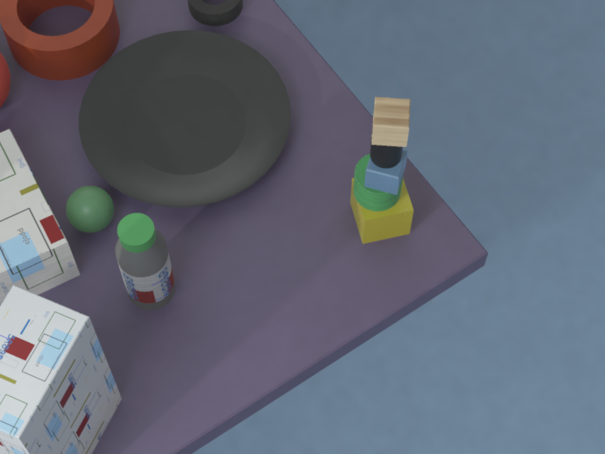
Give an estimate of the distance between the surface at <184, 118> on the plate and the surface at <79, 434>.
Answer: Approx. 13.5in
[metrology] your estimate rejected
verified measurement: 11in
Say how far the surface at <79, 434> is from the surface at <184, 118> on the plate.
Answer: 11in
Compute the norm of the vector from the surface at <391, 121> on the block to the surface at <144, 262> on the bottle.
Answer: Approx. 7.5in
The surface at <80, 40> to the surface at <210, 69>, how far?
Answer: Approx. 4.1in
